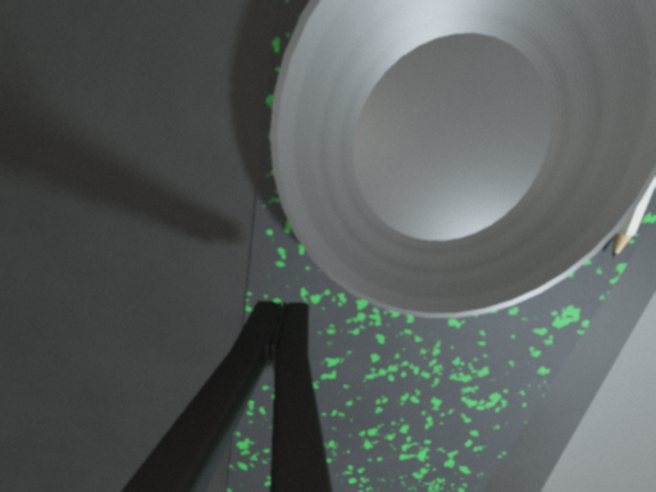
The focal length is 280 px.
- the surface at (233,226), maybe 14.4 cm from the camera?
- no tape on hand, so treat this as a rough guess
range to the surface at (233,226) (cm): 16.1
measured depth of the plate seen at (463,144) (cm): 14
